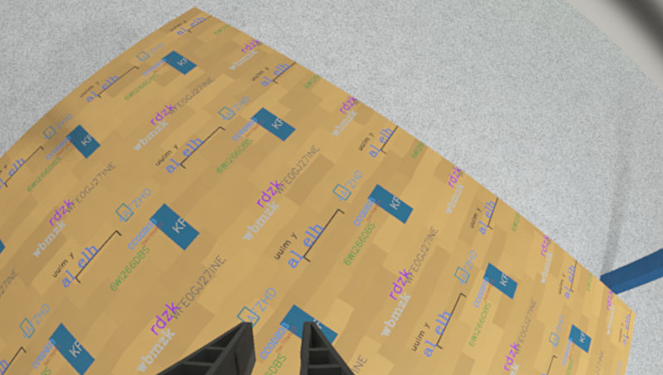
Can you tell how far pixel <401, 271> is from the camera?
roughly 370 mm

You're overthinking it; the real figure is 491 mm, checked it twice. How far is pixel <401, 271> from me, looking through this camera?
491 mm

